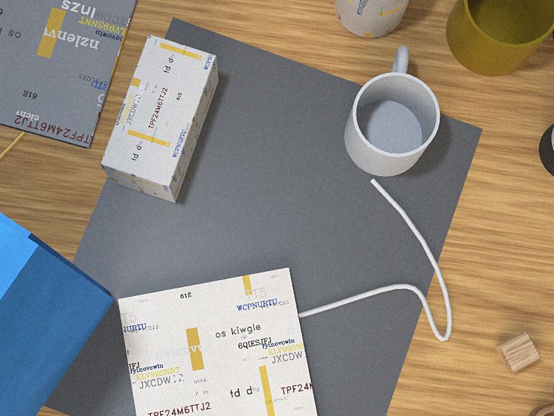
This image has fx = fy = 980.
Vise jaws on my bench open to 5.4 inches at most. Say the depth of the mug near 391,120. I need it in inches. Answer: Roughly 36.7 inches
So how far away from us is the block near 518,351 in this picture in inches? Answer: Roughly 34.7 inches
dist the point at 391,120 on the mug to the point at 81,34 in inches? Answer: Roughly 12 inches
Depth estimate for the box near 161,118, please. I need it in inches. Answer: Roughly 33.7 inches
